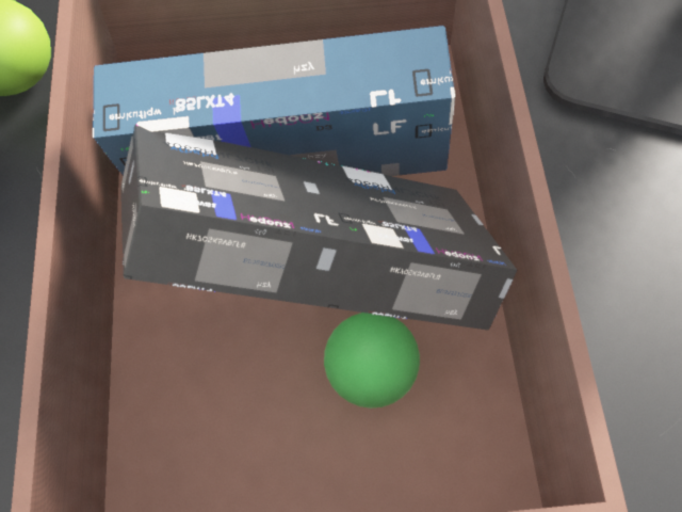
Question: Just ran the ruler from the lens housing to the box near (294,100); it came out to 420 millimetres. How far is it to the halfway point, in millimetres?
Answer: 210 millimetres

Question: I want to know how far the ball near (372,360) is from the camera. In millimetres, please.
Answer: 460 millimetres

